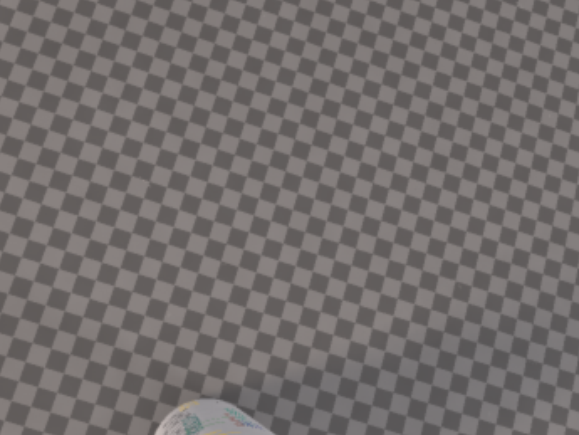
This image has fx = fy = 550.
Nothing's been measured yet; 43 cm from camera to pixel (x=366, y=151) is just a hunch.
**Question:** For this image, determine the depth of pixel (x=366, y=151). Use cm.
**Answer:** 31 cm

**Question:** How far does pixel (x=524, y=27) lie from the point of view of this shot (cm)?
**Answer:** 35.2 cm

